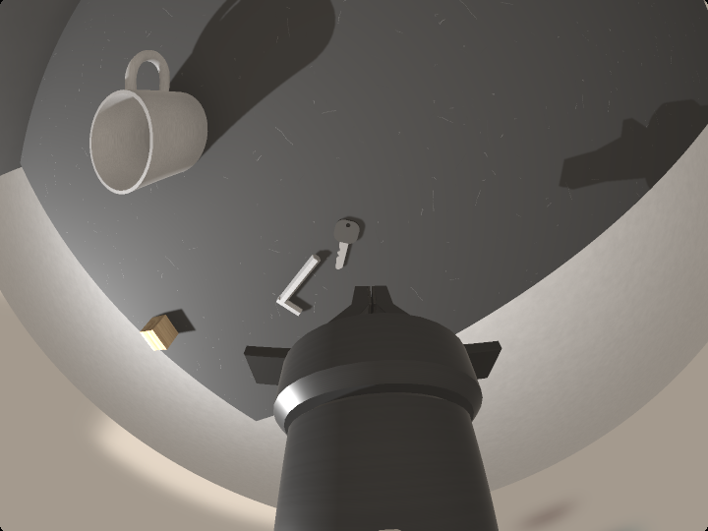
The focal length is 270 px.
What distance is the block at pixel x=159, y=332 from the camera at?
29.5 cm
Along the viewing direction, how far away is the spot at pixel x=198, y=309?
30.5 cm
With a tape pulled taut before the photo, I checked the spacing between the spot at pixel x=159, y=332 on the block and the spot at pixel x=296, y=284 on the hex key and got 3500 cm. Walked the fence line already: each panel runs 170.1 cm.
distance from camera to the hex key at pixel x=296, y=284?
26.9 cm
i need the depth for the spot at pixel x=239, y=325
31.3 cm
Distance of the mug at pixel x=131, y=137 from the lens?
18.1 cm
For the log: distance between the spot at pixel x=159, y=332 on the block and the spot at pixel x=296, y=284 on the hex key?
3500 cm can't be right. It looks like about 21.6 cm.
